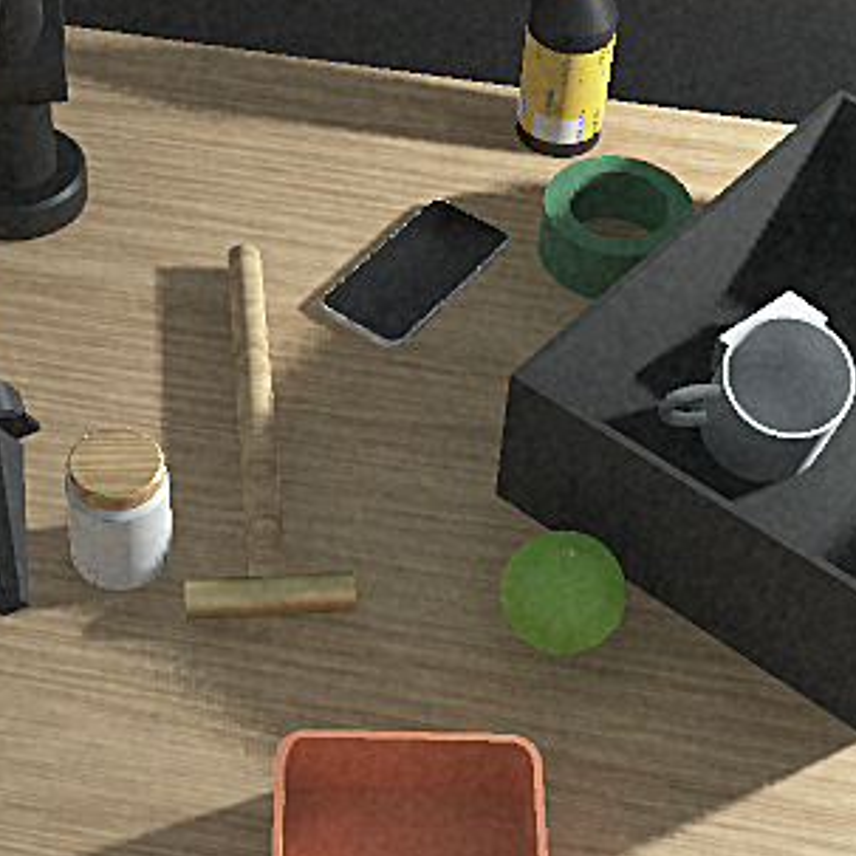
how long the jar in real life Looks like 0.11 m.
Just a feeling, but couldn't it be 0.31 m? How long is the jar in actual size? Probably 0.11 m.
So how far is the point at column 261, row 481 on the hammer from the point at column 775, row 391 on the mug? About 0.37 m, straight-line.
